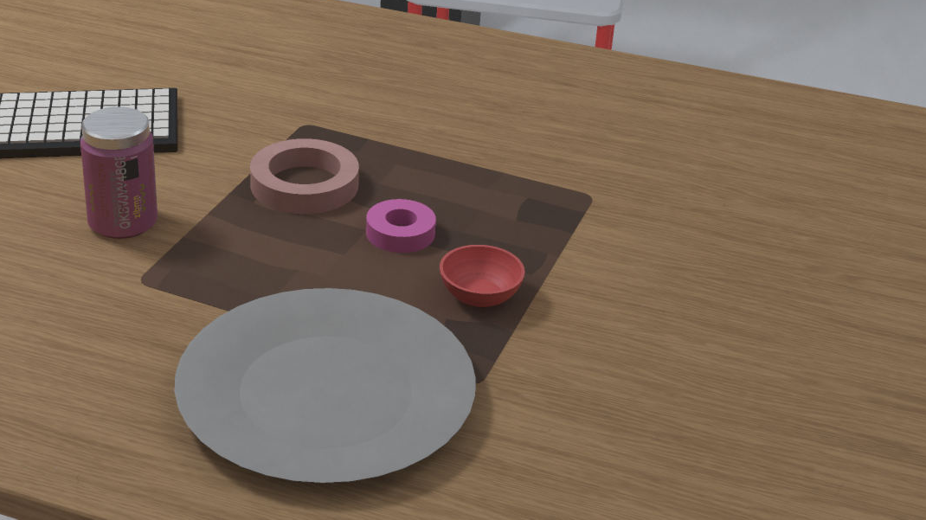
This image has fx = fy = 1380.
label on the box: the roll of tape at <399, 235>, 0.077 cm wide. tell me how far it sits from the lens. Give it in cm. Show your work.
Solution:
0.077 cm can't be right, so I'll go by the picture.
Actual size ~ 6.8 cm
Endpoints: (366, 225), (434, 225)
Size in the image = 434 - 366 = 68 px
Distance from the camera = focal length * actual size / size in the image = 1380 * 6.8 / 68 = 138.0 cm
